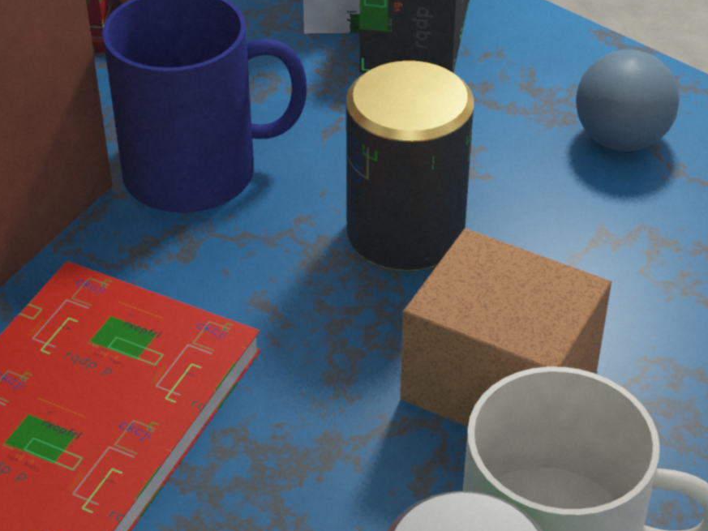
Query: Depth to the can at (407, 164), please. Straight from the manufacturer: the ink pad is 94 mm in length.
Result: I'd say 847 mm.
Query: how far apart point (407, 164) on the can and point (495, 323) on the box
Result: ~118 mm
